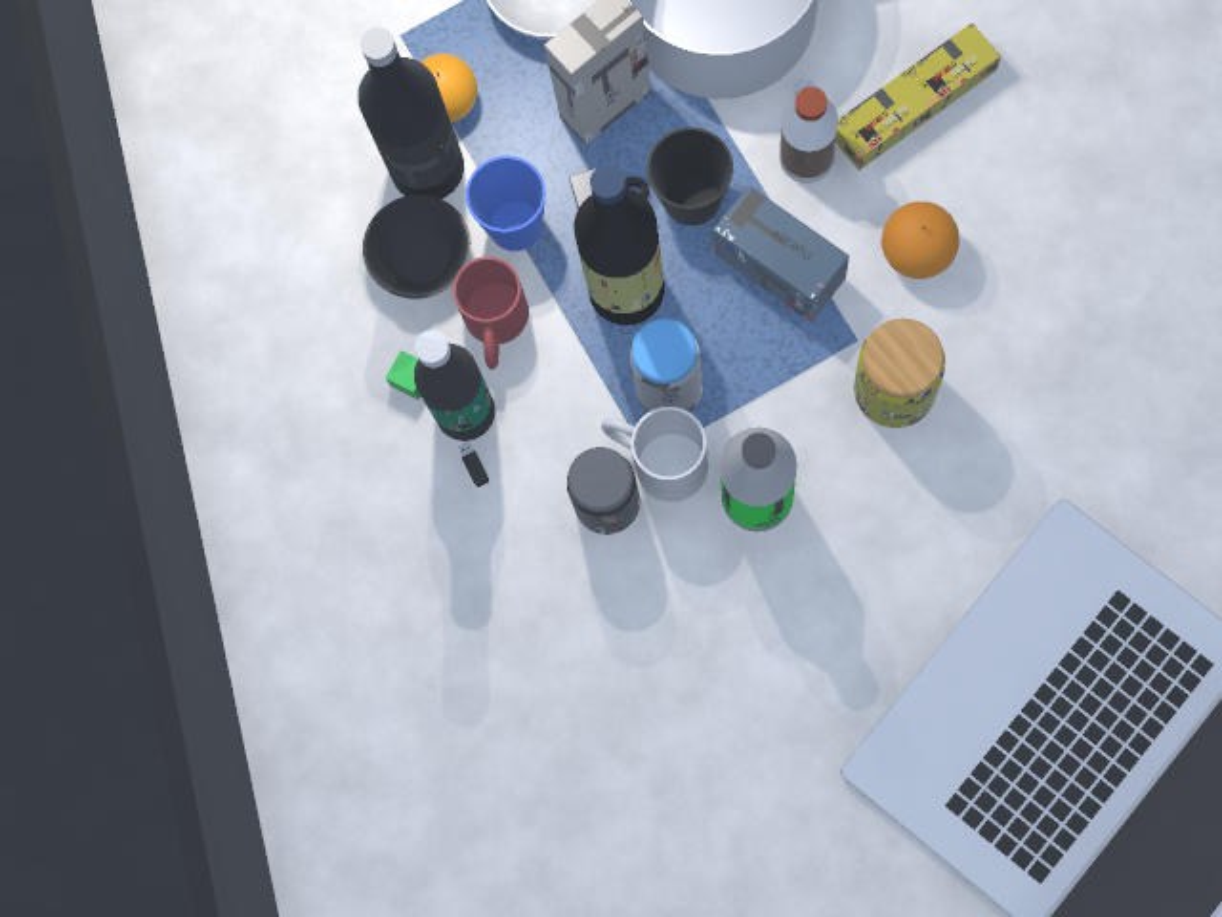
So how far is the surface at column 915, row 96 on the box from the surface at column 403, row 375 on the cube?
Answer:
About 0.58 metres.
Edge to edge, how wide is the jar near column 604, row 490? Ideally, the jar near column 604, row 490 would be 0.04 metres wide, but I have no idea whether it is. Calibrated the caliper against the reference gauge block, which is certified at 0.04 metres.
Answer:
About 0.06 metres.
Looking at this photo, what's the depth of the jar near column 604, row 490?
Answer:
About 1.93 metres.
